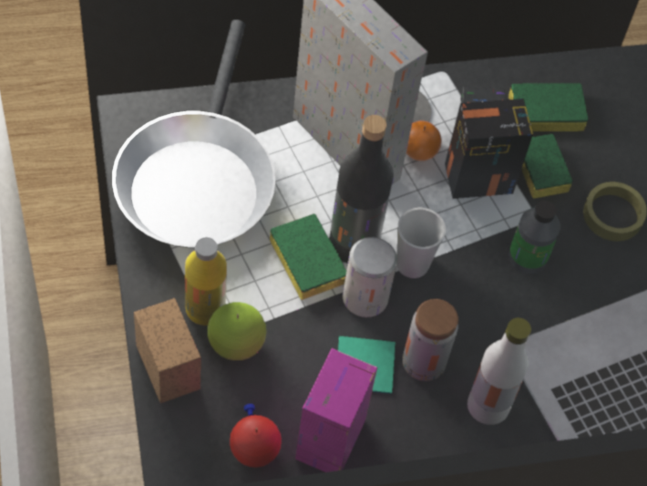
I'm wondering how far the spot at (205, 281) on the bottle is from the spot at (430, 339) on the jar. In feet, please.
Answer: 1 ft
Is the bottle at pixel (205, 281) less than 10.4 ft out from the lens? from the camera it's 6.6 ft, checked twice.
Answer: Yes
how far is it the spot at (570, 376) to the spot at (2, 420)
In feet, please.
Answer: 2.7 ft
